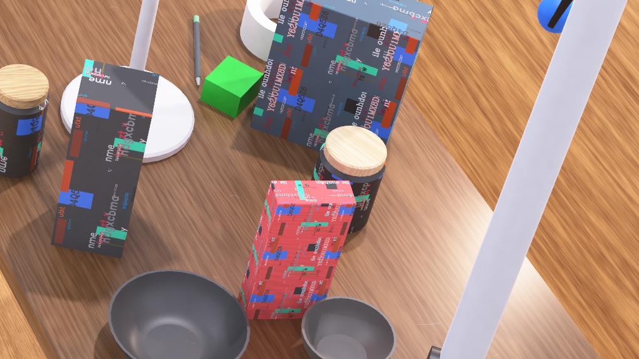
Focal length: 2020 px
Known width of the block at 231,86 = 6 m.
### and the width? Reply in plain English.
That 6 m doesn't fit this picture. I'd estimate 6 cm.

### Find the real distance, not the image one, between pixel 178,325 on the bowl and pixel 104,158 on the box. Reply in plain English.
roughly 20 cm

